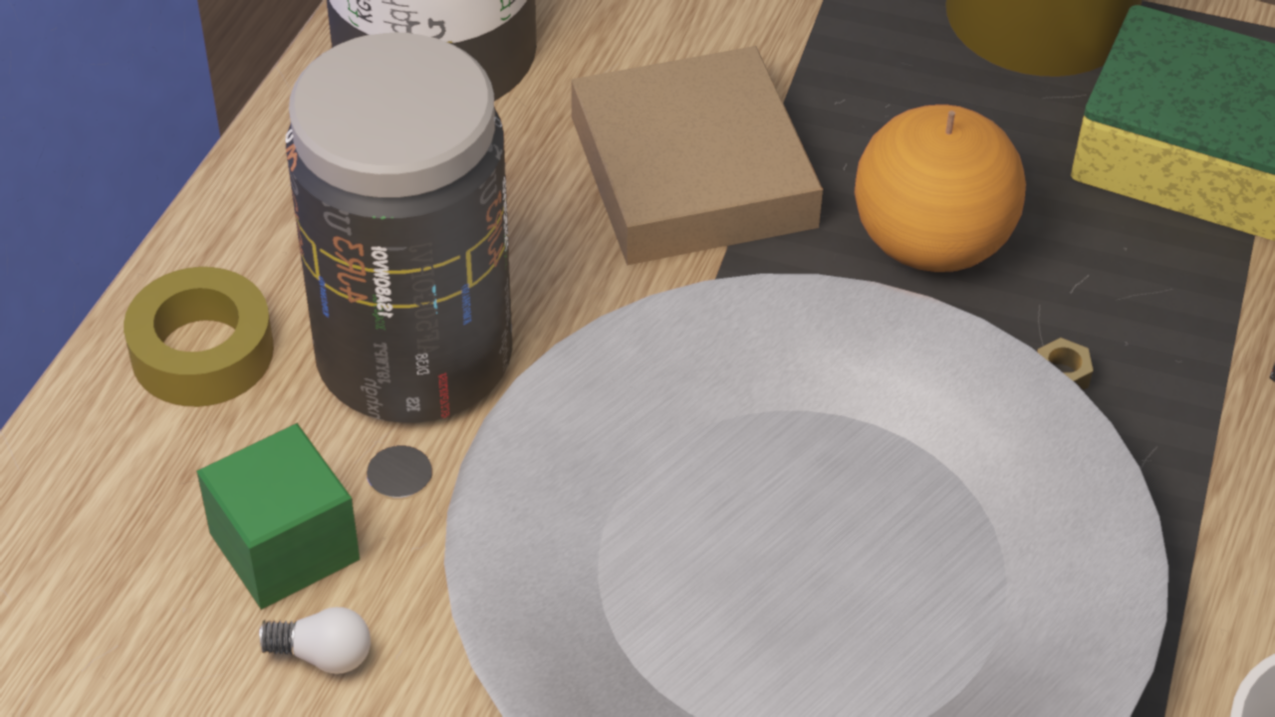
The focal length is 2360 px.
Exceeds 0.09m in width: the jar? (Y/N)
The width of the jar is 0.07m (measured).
N
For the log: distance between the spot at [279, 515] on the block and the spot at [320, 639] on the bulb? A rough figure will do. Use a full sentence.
Measured in 3D, the distance from the spot at [279, 515] on the block to the spot at [320, 639] on the bulb is 0.04m.
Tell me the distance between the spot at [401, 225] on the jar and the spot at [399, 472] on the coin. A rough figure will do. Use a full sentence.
Taking depth into account, the spot at [401, 225] on the jar and the spot at [399, 472] on the coin are 0.11m apart.
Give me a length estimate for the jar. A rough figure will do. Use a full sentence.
The true length of the jar, not its pixel size, is 0.14m.
